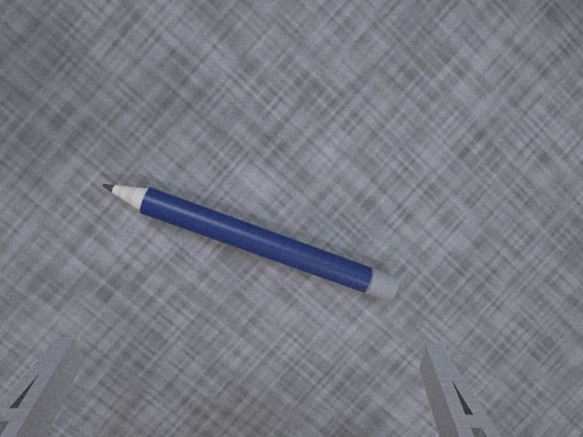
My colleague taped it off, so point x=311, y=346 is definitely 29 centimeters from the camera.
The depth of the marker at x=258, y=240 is 26.2 centimeters.
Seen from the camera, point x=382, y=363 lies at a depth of 29.6 centimeters.
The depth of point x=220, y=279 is 28 centimeters.
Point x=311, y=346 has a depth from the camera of 29 centimeters.
